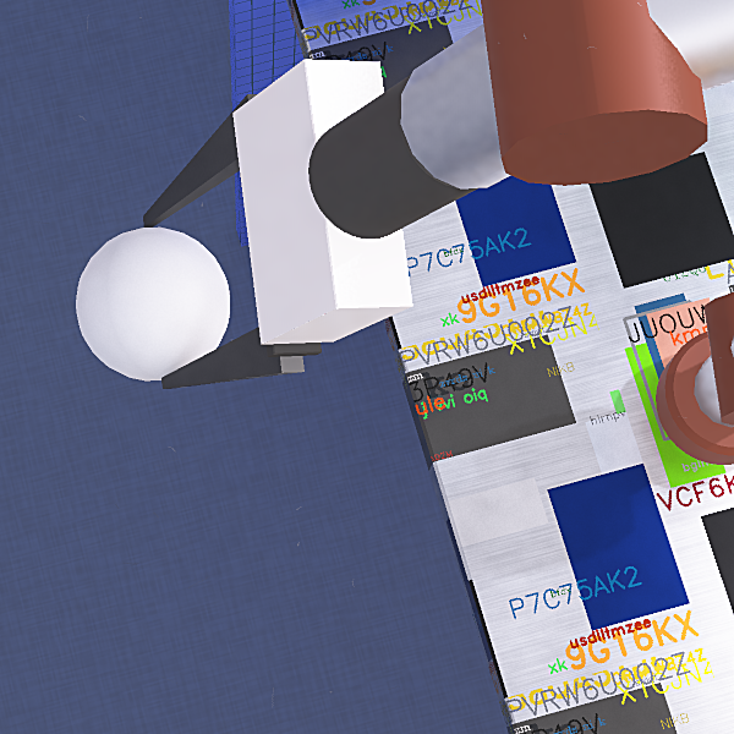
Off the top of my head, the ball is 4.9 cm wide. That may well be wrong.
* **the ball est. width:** 6.6 cm
